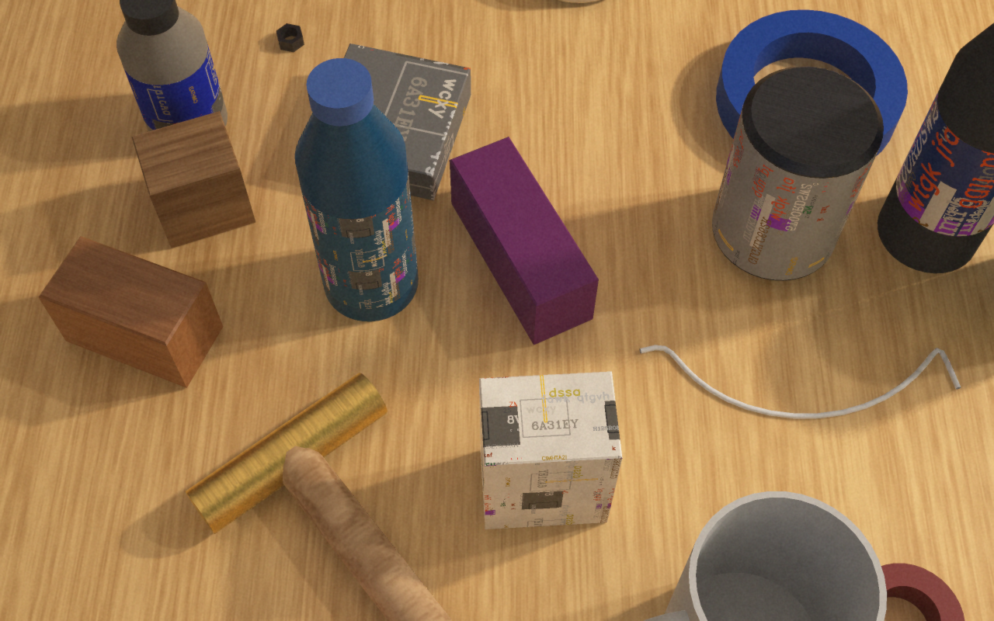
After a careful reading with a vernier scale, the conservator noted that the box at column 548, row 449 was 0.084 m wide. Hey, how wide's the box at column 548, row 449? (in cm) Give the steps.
Physical size = 8.4 cm, as given
There's nothing to calculate: the width is 8.4 cm.
